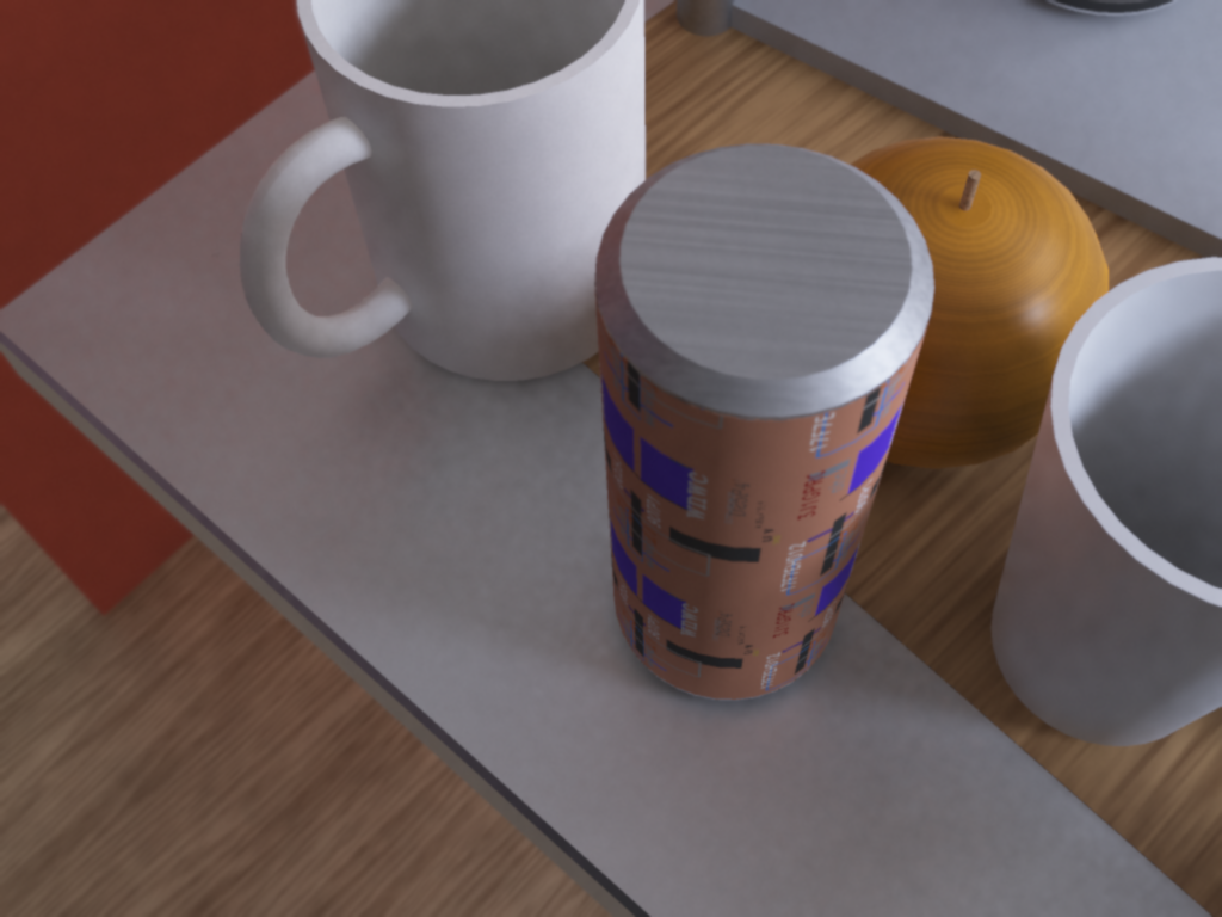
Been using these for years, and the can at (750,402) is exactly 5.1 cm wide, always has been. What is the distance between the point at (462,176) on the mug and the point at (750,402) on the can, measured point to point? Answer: 11.5 cm
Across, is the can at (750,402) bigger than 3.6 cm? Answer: yep
